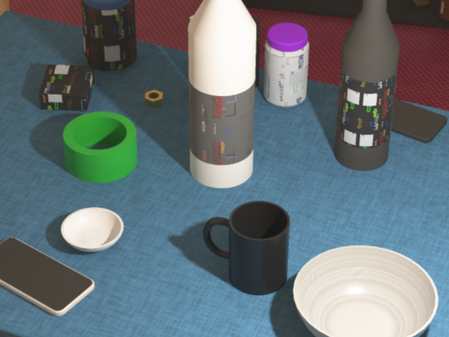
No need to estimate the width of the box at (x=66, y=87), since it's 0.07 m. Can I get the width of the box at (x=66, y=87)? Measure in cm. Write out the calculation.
True size = 7.0 cm (your figure)
Answer: 7.0 cm
